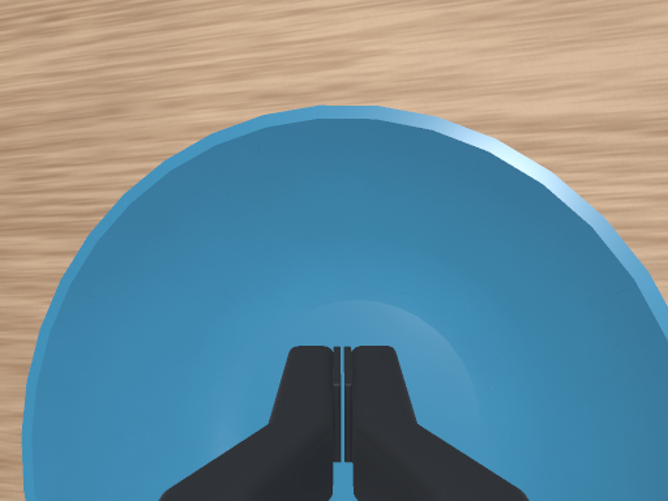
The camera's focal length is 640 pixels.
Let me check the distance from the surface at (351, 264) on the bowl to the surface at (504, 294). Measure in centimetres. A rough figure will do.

4

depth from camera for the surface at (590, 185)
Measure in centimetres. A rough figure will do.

17

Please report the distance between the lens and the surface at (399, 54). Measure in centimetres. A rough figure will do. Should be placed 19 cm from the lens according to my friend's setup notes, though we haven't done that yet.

18

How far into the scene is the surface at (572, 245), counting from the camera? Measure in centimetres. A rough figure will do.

14

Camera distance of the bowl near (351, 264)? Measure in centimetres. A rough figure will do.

18

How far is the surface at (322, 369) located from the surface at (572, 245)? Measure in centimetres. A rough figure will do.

6

